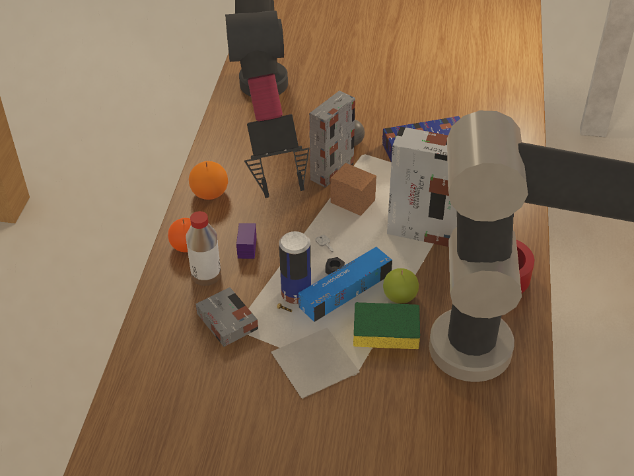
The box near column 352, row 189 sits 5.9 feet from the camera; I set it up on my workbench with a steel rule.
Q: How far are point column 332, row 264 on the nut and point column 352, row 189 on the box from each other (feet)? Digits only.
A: 0.5
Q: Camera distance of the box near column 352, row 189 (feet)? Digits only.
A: 5.9
